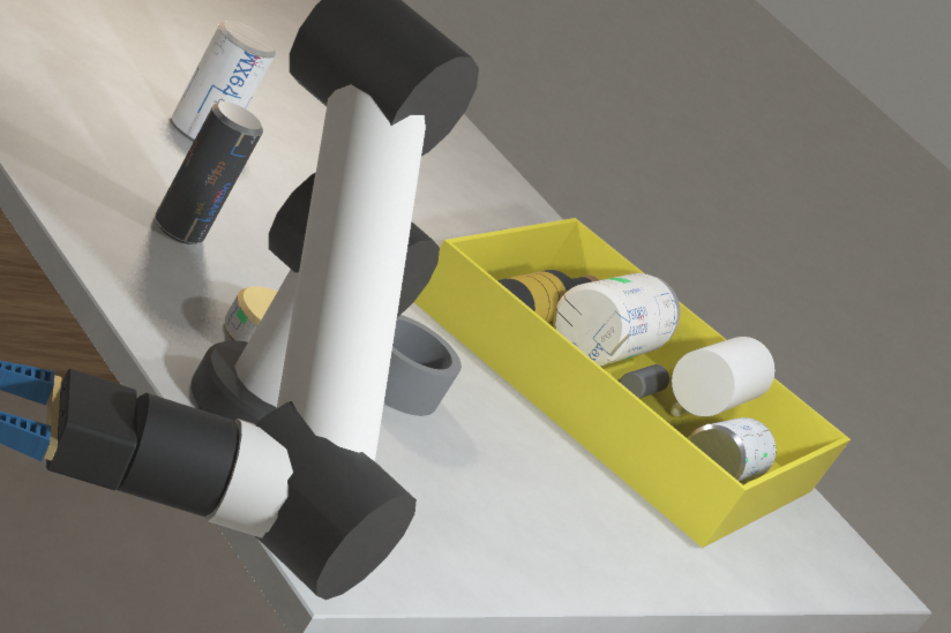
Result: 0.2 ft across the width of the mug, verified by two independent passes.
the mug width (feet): 0.2
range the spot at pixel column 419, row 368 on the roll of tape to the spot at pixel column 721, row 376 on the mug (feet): 1.2
